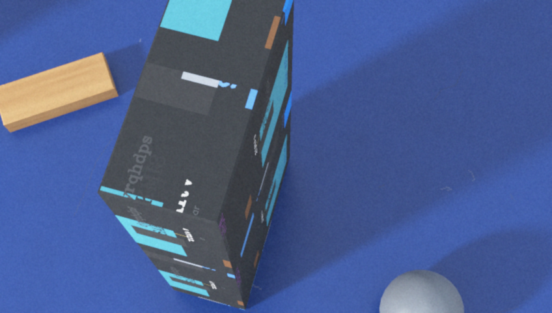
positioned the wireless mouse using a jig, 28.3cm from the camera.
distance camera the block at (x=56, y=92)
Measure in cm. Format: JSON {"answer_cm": 42.5}
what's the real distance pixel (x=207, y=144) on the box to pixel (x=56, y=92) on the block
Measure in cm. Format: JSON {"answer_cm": 21.2}
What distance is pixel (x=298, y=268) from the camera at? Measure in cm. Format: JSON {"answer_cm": 40.5}
